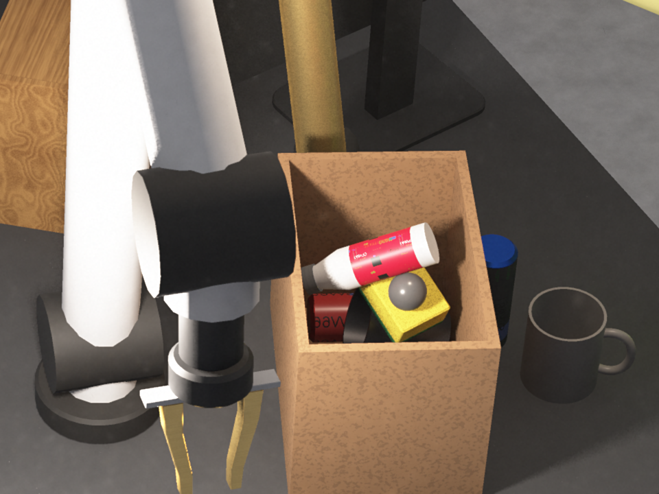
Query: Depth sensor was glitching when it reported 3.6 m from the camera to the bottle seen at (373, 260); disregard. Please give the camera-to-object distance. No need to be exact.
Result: 2.9 m
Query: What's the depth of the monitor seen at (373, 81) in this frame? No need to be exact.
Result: 3.3 m
